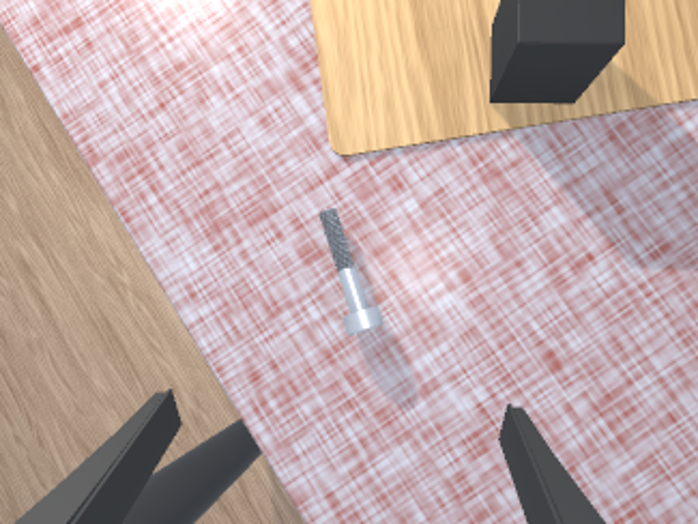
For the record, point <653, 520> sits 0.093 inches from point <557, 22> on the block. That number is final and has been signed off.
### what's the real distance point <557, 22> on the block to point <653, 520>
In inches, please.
0.093 inches can't be right. It looks like about 11 inches.

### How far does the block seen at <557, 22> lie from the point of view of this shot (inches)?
approx. 7.9 inches

